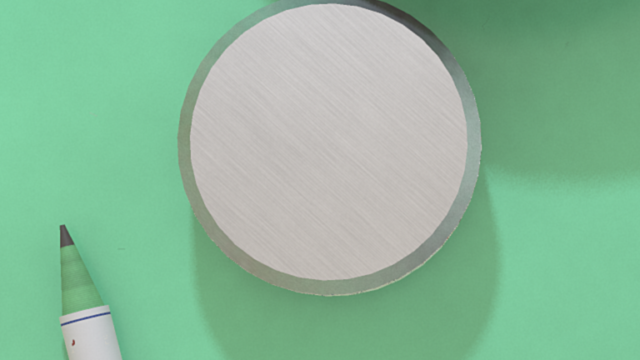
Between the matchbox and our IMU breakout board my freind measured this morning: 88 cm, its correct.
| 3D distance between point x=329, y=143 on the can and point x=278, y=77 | 2 cm |
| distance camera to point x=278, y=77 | 54 cm |
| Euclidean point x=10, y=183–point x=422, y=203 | 13 cm |
